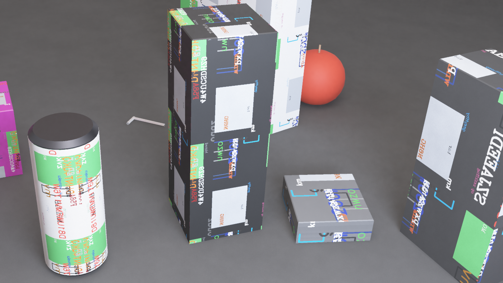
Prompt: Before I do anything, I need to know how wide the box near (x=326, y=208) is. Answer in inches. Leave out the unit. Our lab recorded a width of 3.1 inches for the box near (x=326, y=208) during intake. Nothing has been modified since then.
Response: 3.1

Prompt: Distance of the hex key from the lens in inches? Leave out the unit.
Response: 30.7

